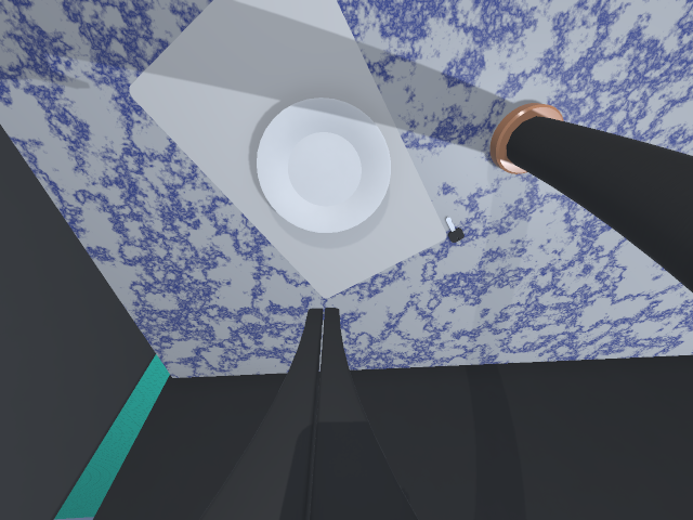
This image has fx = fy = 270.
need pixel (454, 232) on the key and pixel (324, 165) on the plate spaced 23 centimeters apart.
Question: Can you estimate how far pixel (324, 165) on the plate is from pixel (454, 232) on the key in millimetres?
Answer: ~249 mm

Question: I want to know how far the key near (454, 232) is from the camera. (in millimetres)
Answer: ~466 mm

